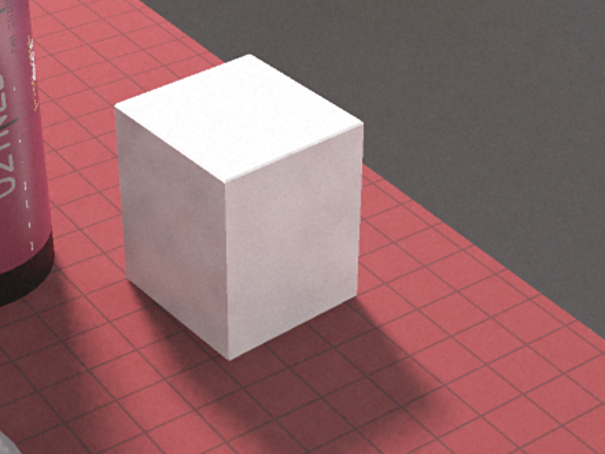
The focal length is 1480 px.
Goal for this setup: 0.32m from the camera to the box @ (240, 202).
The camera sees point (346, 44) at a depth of 2.74m.
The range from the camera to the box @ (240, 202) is 0.5m.
